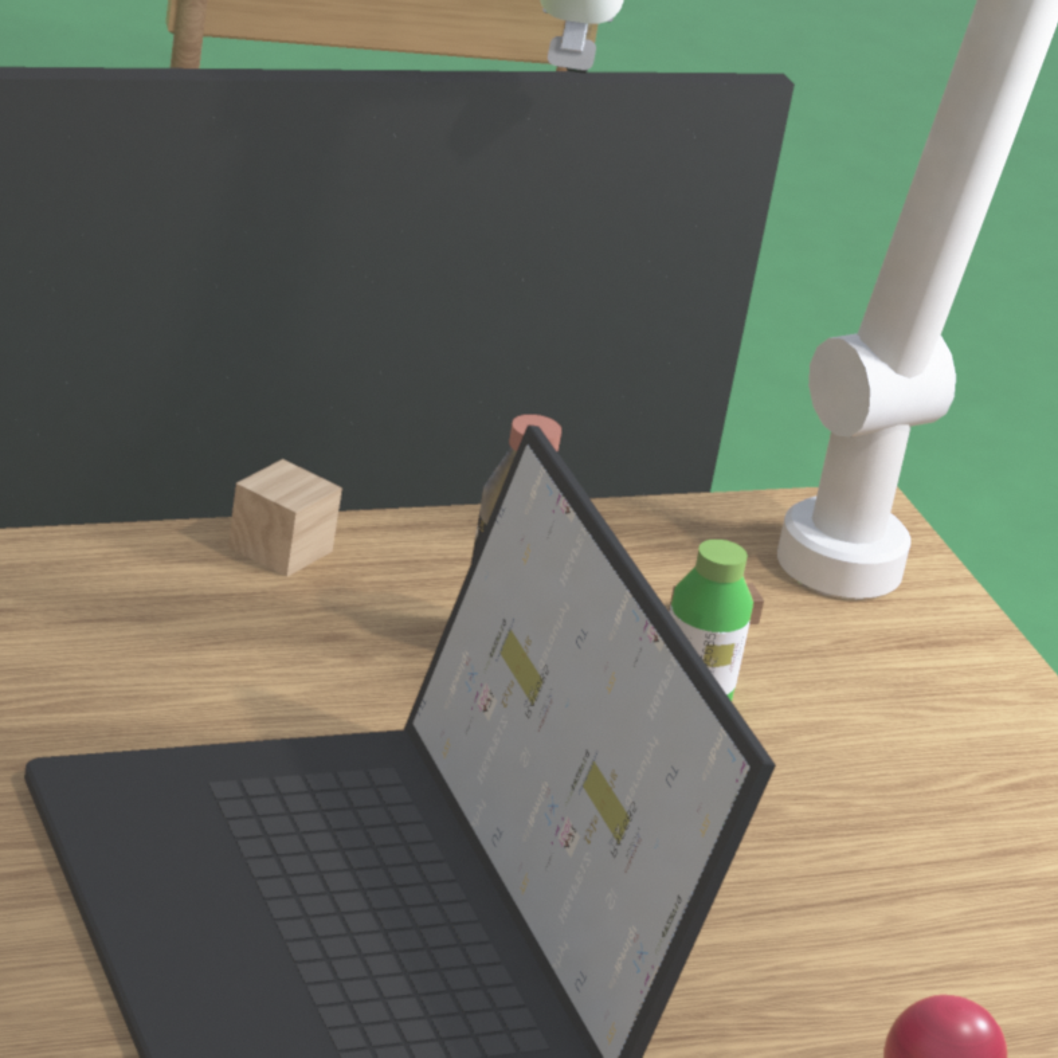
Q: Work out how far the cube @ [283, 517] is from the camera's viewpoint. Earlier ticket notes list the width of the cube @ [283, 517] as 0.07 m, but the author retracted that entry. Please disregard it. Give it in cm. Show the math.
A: True size ≈ 7.1 cm
Edges: (235, 493), (334, 542)
Size in the image = √((334 - 235)² + (542 - 493)²) = 110 px
Focal length ≈ 3560 px
Depth = focal length · true size / size in the image = 3560 · 7.1 / 110 = 229.8 cm
